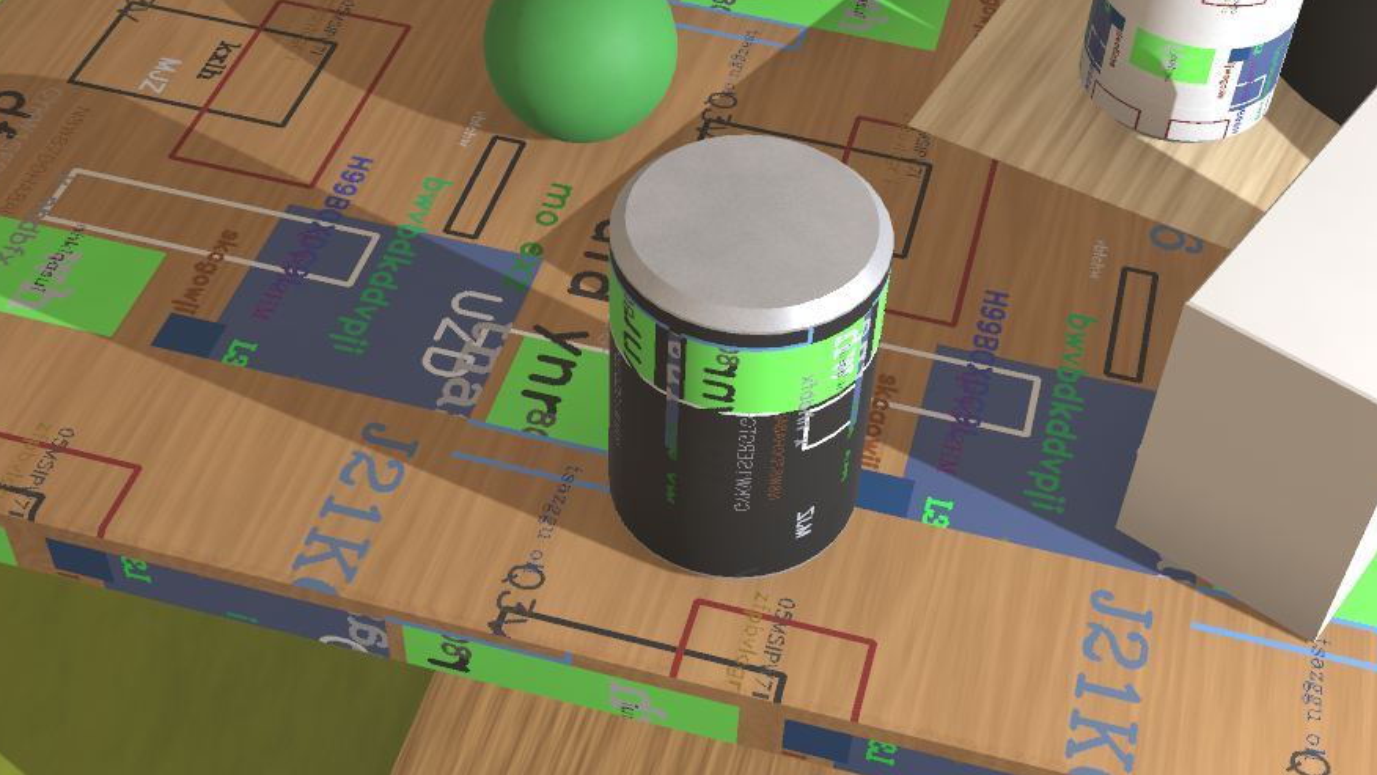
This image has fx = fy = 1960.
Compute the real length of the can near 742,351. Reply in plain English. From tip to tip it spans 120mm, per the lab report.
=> The true length of the can near 742,351, not its pixel size, is 120mm.
